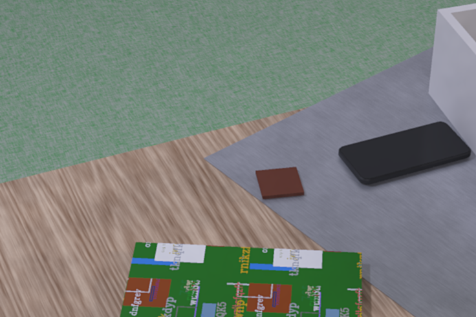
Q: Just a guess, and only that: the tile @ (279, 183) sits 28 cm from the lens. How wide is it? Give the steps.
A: Depth ≈ 146.4 cm
Edges: (258, 184), (300, 180)
Size in pixels = √((300 − 258)² + (184 − 180)²) = 42 px
Focal length ≈ 1320 px
True size = depth × size in pixels ÷ focal length = 146.4 × 42 ÷ 1320 = 4.7 cm
